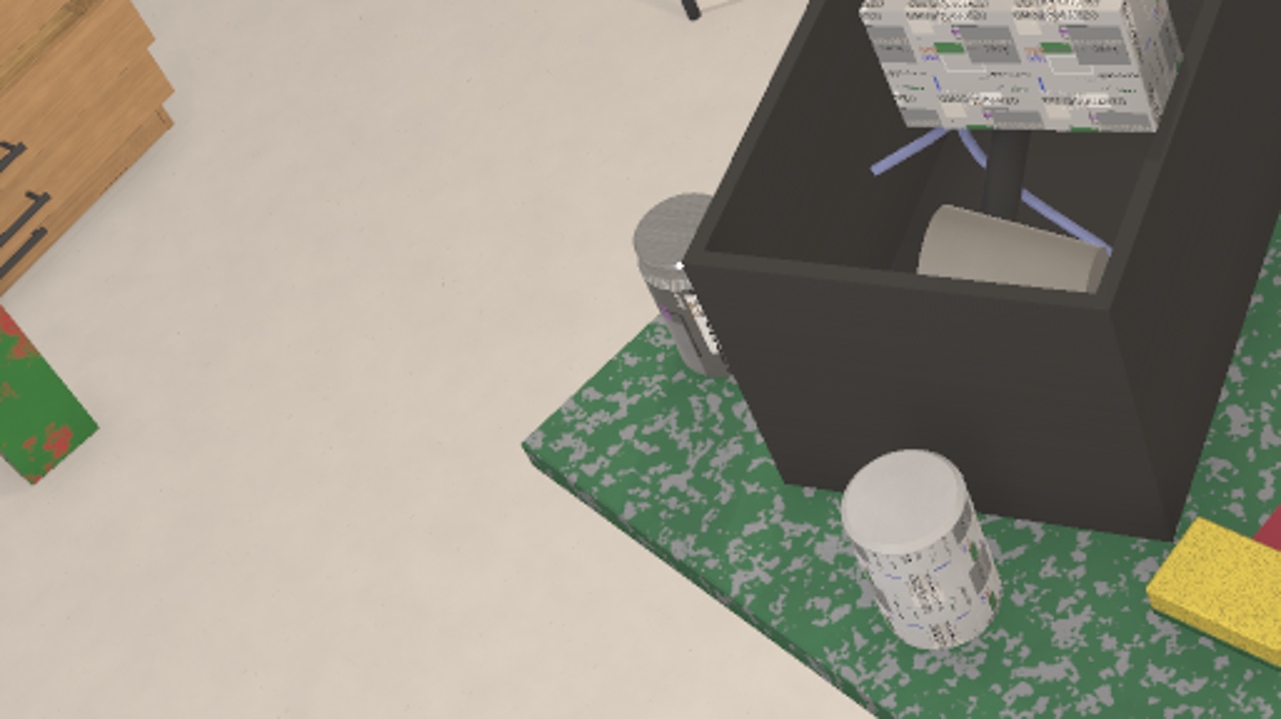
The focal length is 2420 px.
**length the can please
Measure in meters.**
0.12 metres

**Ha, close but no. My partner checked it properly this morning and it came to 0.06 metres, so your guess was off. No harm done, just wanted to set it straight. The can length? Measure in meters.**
0.06 metres

